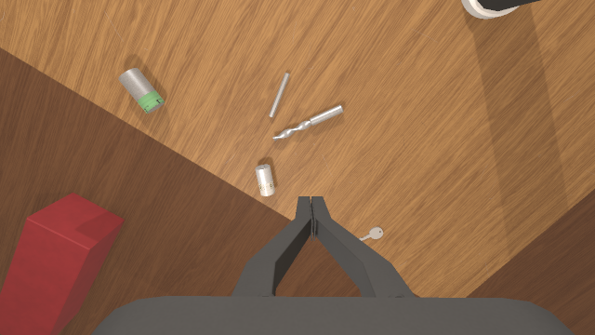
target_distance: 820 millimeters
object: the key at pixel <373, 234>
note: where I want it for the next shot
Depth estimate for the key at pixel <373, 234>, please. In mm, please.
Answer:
I'd estimate 518 millimeters.
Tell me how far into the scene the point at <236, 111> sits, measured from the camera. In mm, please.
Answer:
Around 447 millimeters.
